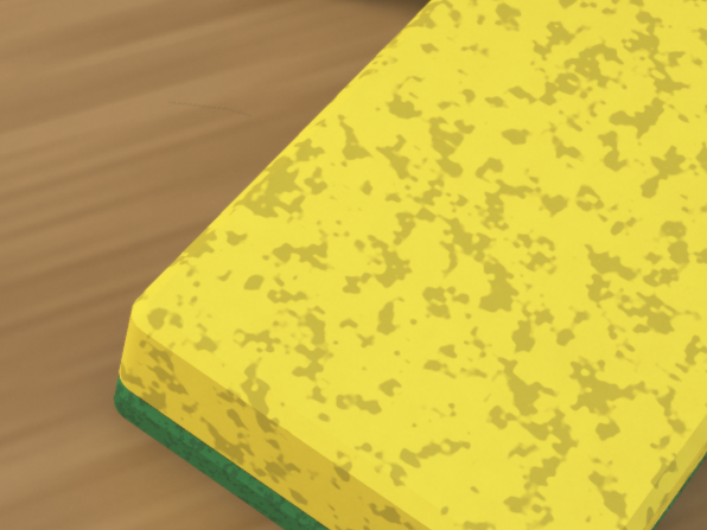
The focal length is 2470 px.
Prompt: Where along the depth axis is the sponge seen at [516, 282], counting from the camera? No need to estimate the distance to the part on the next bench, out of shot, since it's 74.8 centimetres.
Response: around 33.7 centimetres

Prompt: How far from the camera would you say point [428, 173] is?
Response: around 34.6 centimetres

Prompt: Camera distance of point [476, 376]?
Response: around 32.7 centimetres

